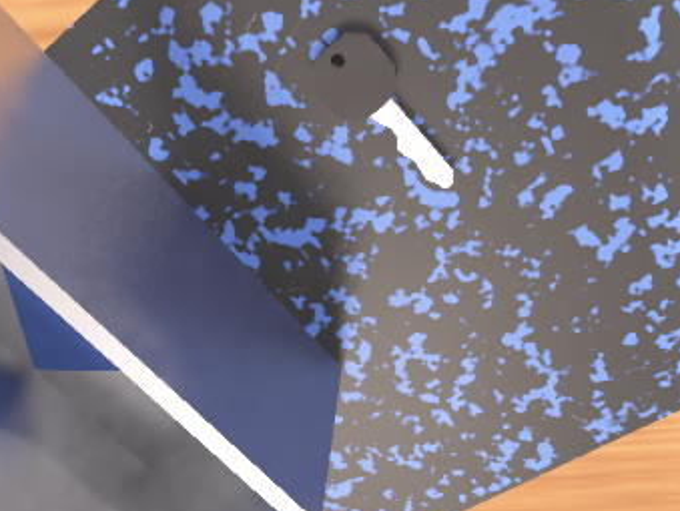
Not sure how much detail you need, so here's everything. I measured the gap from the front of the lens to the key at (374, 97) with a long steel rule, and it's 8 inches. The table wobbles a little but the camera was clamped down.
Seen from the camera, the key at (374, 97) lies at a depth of 8 inches.
